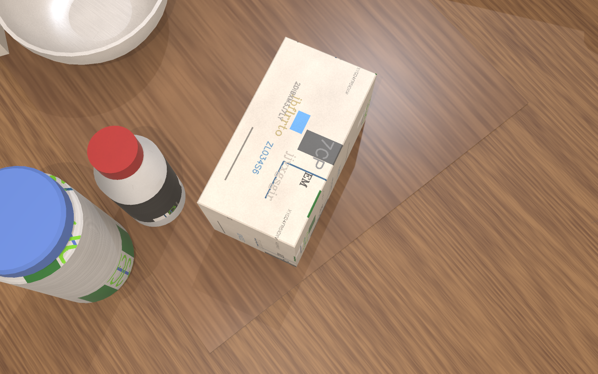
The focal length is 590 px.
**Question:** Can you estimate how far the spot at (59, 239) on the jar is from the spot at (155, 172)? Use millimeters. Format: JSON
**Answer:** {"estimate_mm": 80}

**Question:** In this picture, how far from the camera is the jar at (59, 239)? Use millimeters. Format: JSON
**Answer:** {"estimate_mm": 311}

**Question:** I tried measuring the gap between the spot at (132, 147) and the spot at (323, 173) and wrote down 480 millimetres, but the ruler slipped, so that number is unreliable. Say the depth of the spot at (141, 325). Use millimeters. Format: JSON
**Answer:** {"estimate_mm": 424}

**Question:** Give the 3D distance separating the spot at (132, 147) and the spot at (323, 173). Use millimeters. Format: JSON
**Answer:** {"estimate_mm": 118}

